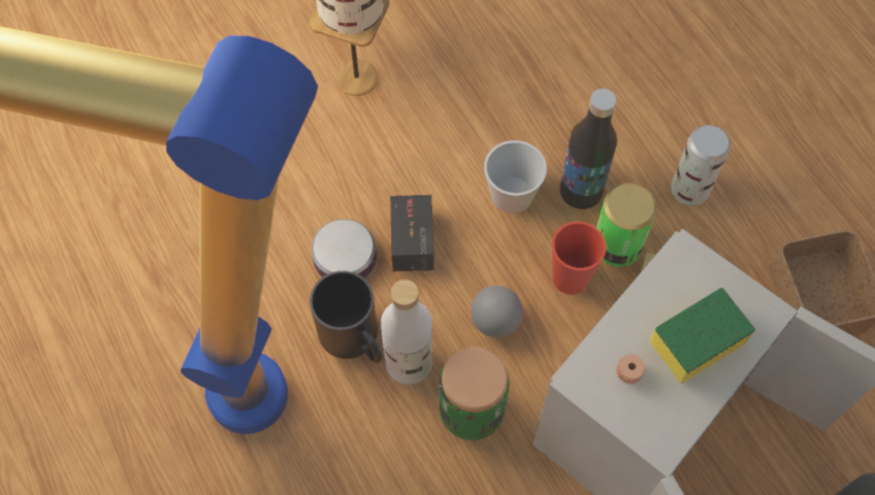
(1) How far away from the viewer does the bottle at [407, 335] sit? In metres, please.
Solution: 1.33
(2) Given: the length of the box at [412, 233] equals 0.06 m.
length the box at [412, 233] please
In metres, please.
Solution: 0.06
